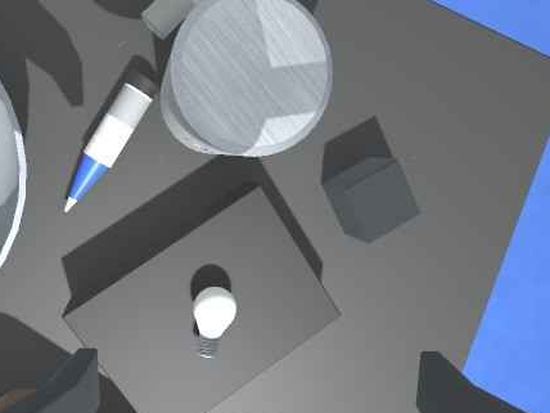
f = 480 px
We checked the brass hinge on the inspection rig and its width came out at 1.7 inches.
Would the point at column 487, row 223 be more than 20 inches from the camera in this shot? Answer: No.
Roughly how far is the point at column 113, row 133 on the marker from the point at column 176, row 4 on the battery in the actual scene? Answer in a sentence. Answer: It's about 3 inches.
